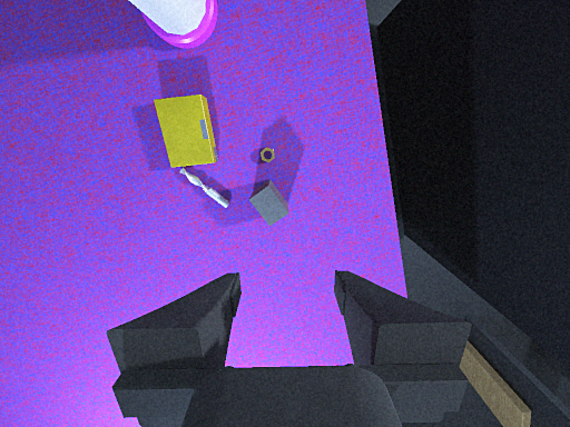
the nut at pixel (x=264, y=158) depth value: 34.1 cm
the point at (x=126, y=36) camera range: 29.9 cm
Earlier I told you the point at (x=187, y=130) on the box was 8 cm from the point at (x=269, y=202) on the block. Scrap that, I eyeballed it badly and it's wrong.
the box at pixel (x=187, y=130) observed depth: 31.3 cm
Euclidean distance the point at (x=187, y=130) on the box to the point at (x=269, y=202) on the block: 14.8 cm
